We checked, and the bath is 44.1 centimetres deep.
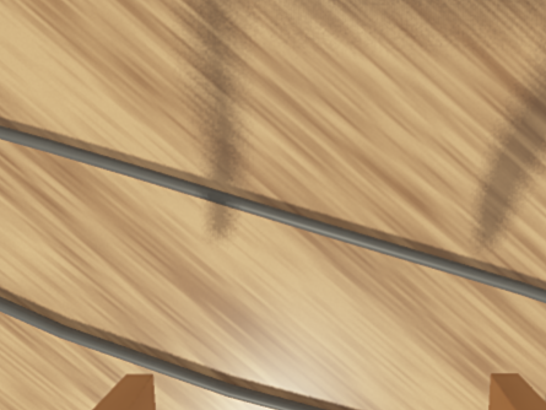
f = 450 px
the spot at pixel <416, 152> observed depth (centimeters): 13.7
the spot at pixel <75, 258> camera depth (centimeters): 15.7
